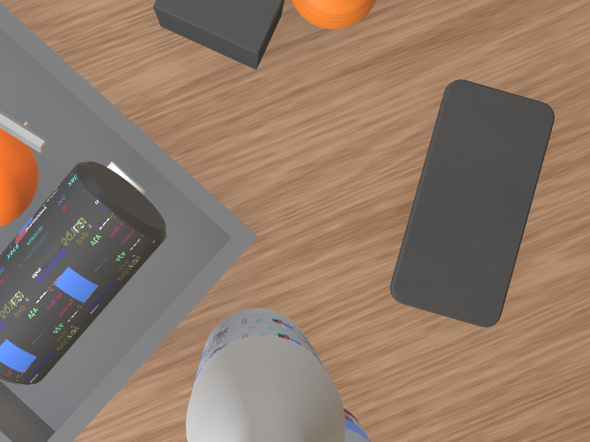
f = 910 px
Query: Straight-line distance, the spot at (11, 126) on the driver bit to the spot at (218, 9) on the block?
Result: 0.148m
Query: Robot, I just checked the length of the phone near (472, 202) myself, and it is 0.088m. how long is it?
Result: 0.088m
